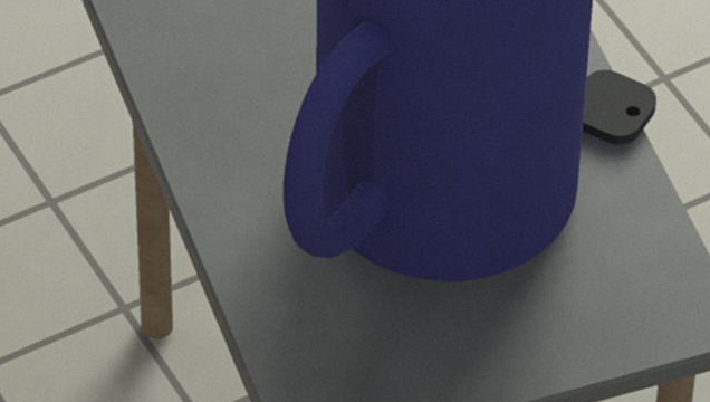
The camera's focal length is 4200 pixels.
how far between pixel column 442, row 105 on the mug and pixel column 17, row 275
~26.4 cm

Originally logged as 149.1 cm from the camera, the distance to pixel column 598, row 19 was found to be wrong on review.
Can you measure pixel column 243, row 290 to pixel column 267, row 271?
~0.9 cm

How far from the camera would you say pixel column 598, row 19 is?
~135.8 cm

